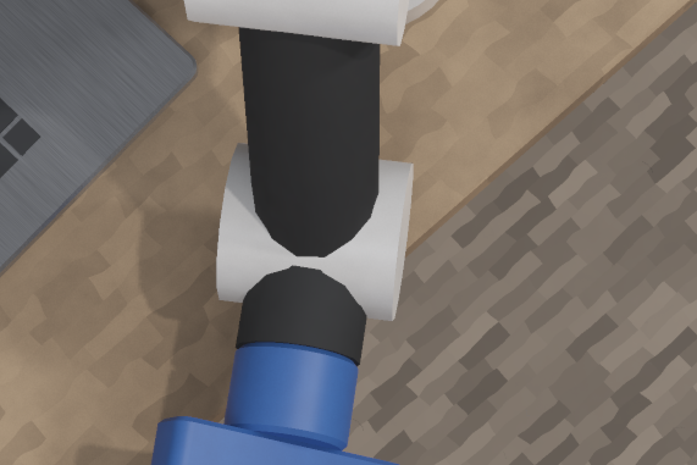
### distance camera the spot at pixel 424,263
2.19 meters

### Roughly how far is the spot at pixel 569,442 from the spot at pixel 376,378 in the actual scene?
0.2 meters

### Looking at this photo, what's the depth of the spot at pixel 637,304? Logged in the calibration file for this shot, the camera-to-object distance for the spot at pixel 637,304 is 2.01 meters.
2.01 meters

